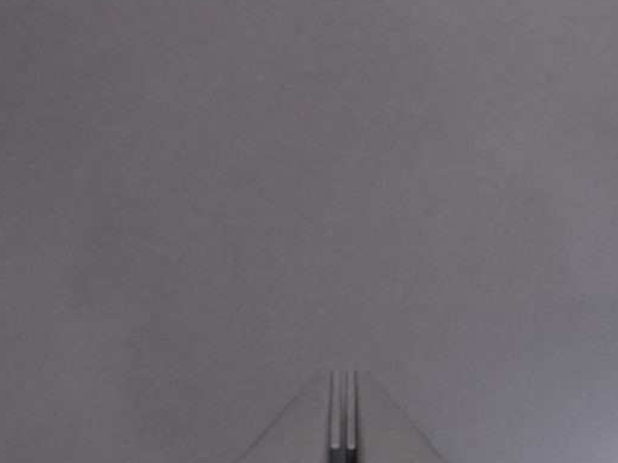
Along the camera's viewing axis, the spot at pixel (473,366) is 13 centimetres out.
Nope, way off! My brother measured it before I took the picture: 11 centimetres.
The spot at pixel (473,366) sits 11 centimetres from the camera.
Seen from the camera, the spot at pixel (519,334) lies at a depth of 11 centimetres.
